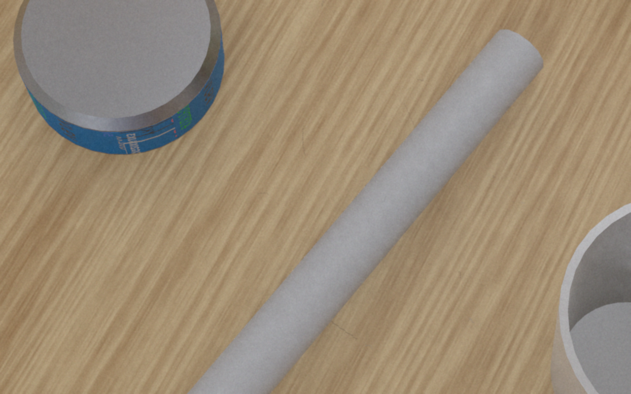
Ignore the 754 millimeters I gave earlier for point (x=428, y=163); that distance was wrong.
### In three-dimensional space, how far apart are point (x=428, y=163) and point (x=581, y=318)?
88 millimeters

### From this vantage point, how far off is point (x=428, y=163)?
544 millimeters

